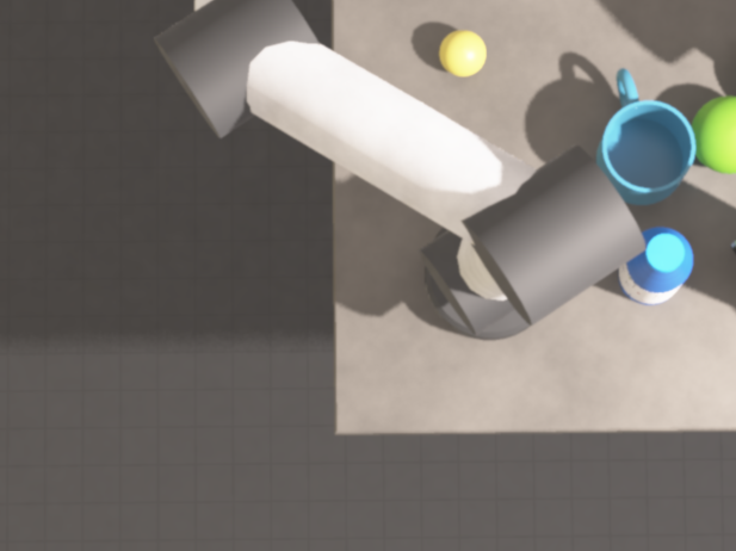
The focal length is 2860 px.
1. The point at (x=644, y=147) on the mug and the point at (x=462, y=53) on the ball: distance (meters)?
0.2
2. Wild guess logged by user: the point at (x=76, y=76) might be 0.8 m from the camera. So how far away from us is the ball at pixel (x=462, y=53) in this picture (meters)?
2.5
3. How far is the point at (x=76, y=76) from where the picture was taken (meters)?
3.4
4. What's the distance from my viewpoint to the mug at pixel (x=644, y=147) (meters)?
2.5
